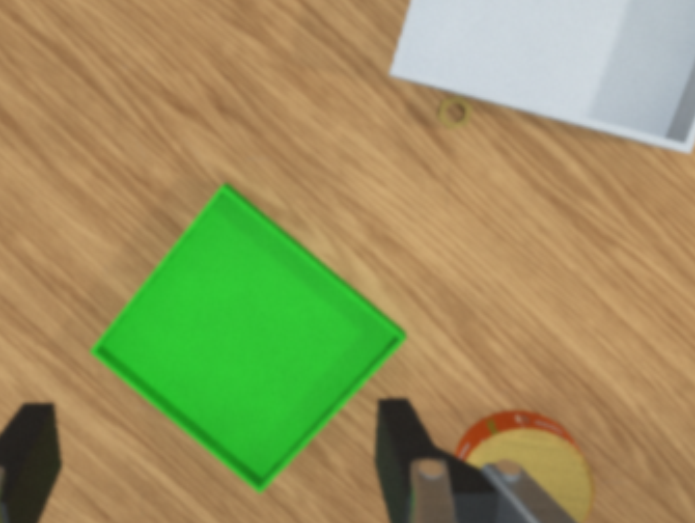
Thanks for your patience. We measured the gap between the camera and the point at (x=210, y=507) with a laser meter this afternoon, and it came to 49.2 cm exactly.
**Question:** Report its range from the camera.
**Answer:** 49.2 cm.

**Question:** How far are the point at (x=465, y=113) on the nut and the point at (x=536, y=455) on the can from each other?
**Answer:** 22.2 cm.

